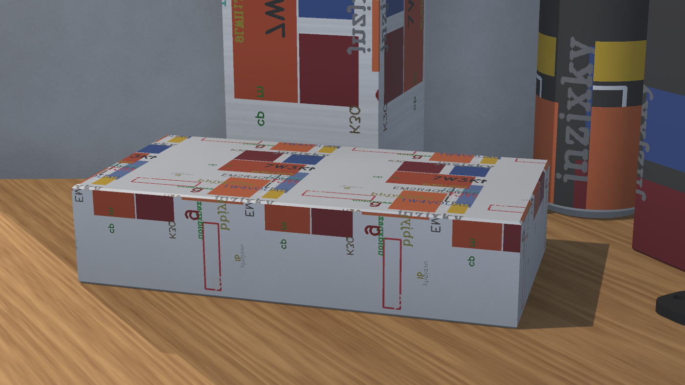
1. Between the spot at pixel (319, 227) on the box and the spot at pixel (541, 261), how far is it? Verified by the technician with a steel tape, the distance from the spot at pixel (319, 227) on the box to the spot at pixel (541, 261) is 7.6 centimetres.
7.6 centimetres
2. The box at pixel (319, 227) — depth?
29.4 centimetres
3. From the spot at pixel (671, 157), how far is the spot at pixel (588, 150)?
4.4 centimetres
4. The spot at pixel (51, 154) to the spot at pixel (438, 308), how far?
18.8 centimetres
